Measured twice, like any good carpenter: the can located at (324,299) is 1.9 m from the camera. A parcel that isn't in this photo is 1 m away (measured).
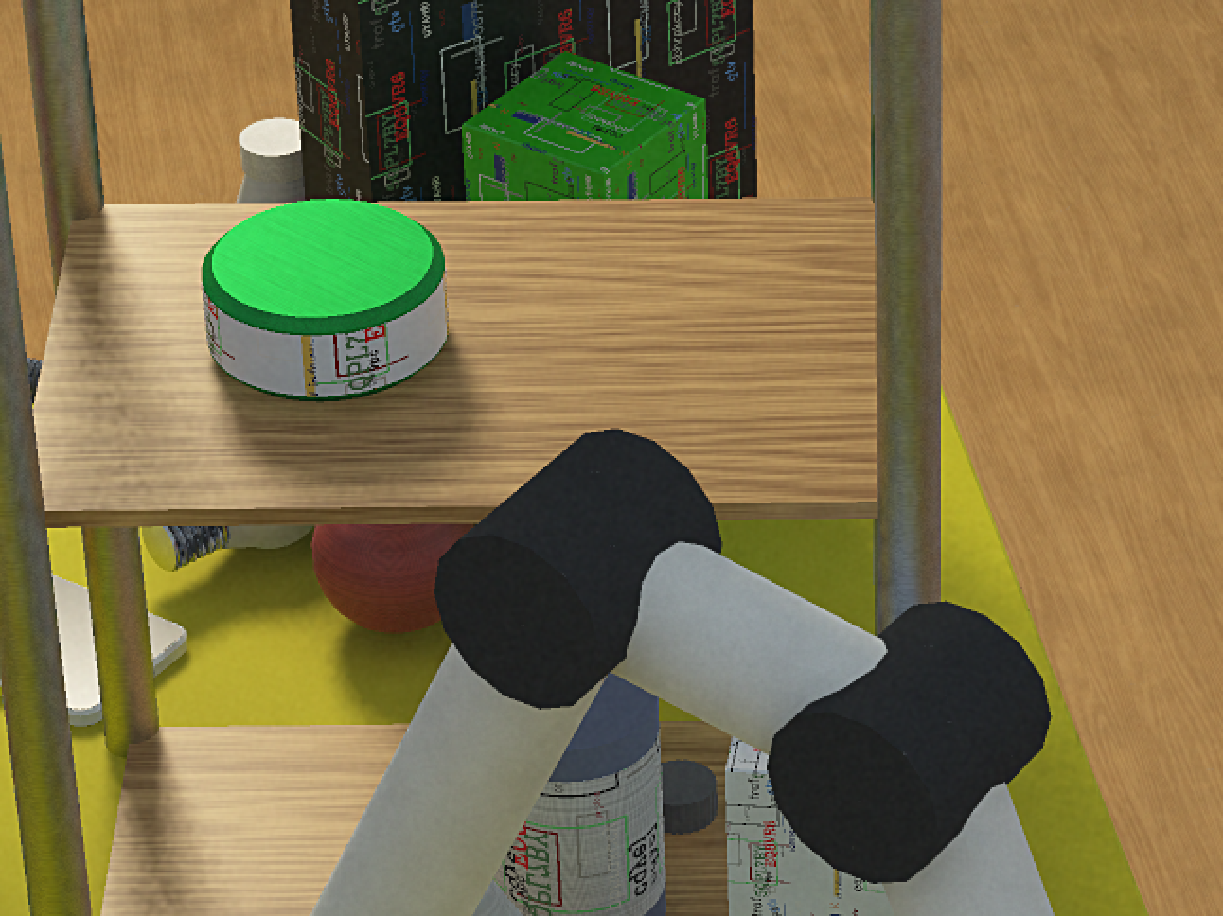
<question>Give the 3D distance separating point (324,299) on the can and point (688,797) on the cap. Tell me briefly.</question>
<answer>Straight line: 0.3 m.</answer>
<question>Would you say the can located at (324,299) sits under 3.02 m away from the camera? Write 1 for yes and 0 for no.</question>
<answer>1</answer>
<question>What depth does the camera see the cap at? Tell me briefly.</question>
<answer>The depth is 2.1 m.</answer>
